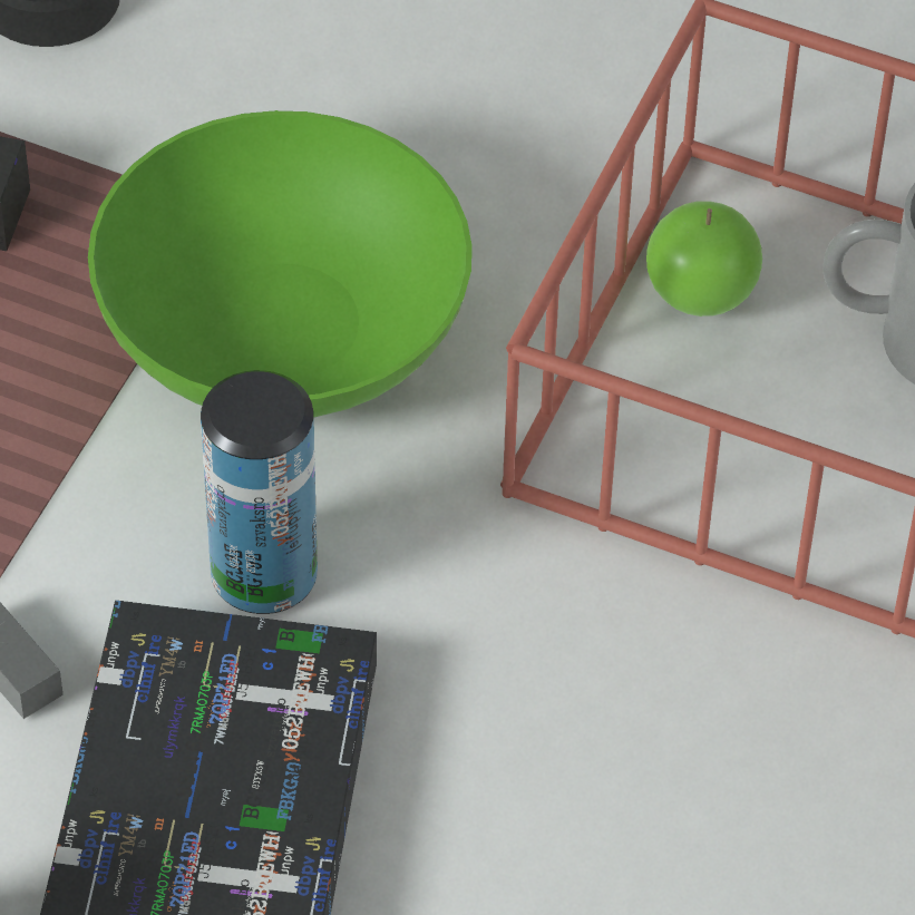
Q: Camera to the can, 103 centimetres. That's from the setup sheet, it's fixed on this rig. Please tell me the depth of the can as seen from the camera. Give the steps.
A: Depth = 103.0 cm, as given
Answer: 103.0 cm
